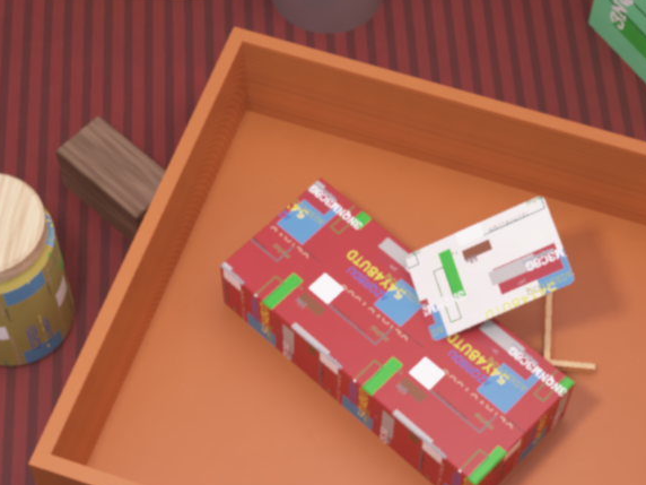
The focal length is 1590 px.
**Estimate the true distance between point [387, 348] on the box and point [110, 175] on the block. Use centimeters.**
20.2

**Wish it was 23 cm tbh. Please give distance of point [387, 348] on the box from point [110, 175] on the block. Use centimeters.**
20.2

